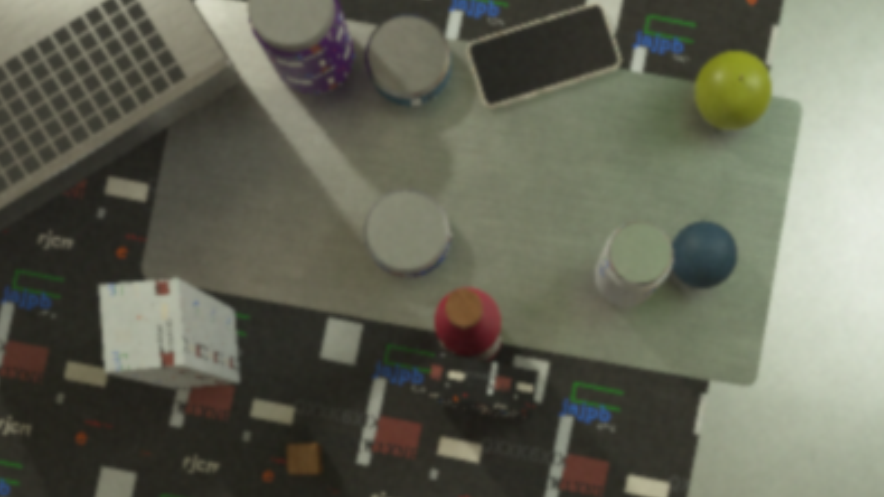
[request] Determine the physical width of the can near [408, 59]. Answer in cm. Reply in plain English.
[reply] 8.4 centimeters, roughly.
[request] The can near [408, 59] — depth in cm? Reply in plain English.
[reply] 118 centimeters or so.
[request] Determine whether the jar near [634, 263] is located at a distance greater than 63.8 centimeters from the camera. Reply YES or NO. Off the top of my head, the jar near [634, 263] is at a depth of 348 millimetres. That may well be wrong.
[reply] YES
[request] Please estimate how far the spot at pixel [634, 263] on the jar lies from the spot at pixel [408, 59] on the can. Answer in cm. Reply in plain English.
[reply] Straight line: 32.2 centimeters.
